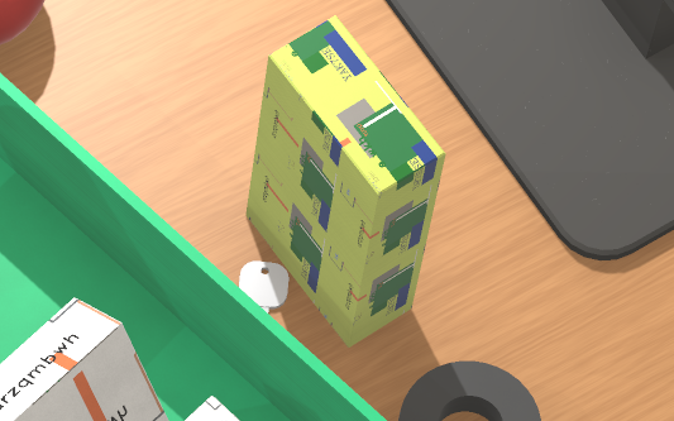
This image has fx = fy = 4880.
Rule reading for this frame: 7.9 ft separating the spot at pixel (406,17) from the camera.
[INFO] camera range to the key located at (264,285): 7.7 ft
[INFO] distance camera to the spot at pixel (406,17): 7.9 ft
